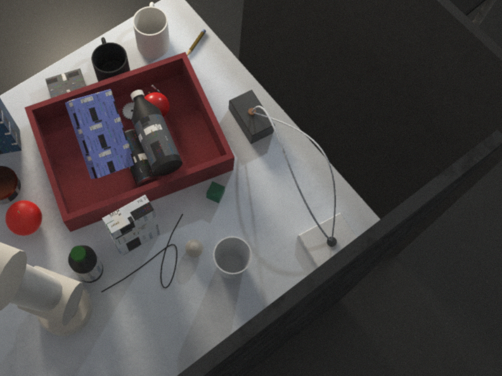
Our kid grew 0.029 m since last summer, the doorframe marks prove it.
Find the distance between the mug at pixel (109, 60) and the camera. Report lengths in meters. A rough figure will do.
I'd estimate 1.6 m.

